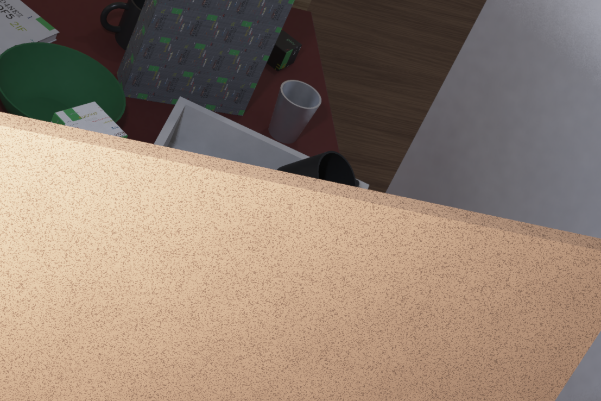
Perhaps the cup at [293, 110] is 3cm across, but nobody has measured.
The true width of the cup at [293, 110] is 6cm.
